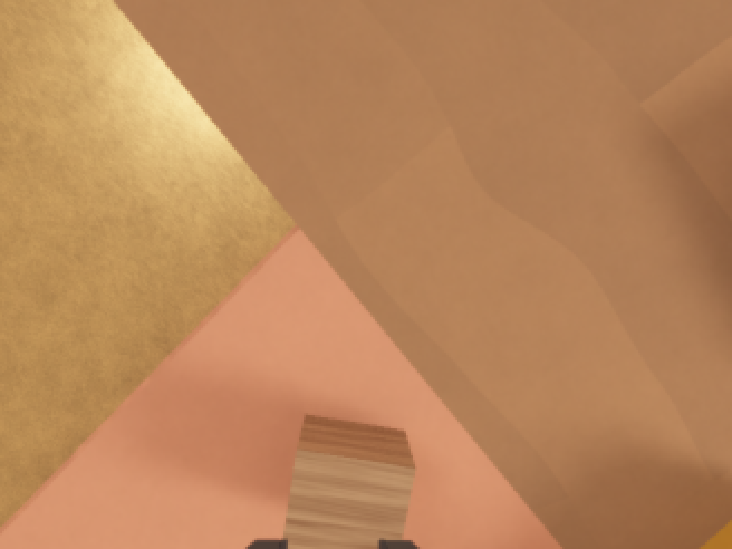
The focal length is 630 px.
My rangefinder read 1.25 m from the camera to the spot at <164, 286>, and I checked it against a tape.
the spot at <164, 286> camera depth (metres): 1.25
